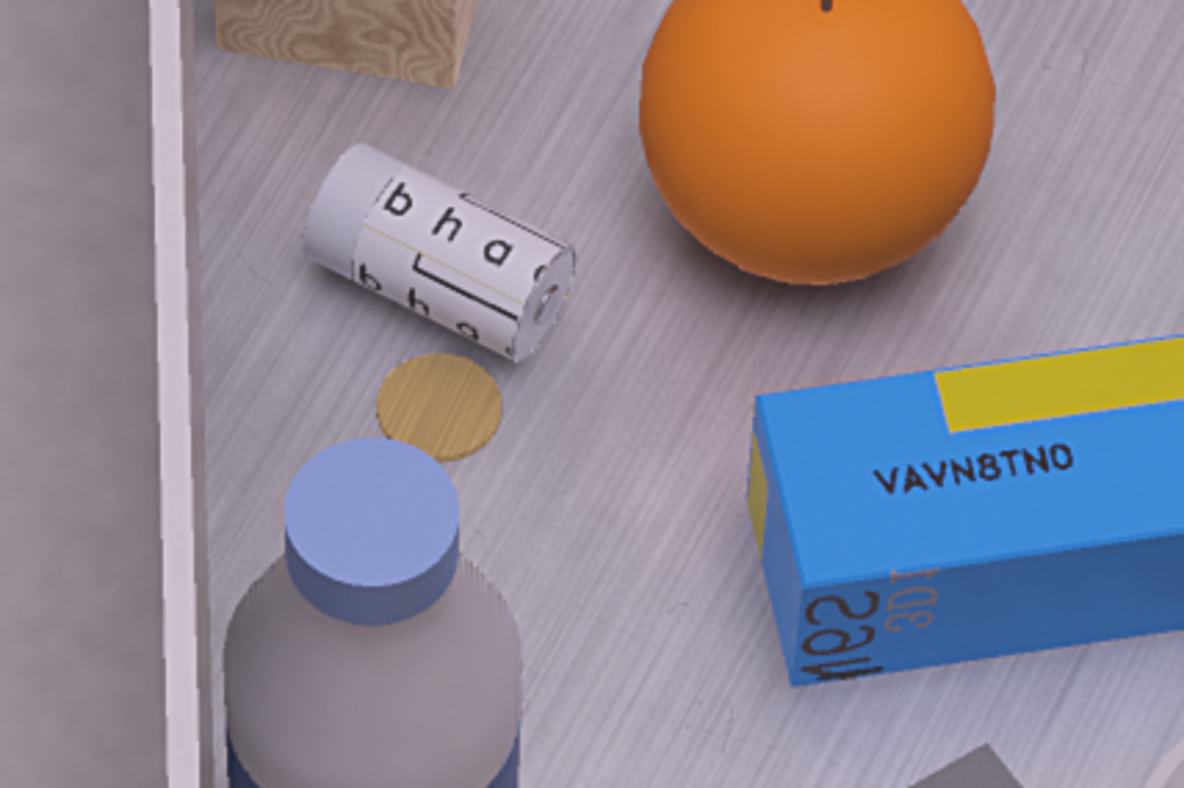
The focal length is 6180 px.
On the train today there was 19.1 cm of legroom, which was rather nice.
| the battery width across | 2.6 cm. |
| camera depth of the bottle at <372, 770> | 107.9 cm. |
